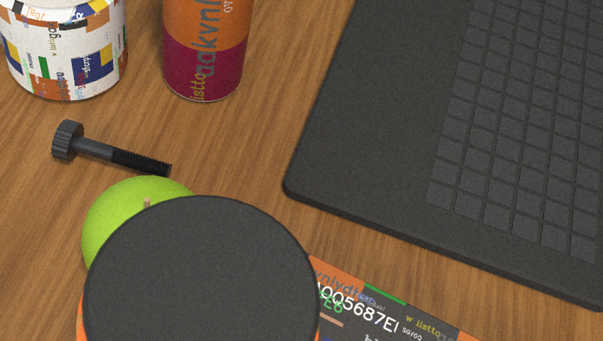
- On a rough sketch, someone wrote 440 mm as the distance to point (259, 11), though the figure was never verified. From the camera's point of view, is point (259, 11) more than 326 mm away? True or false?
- True
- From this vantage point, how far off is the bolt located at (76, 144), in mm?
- 384 mm
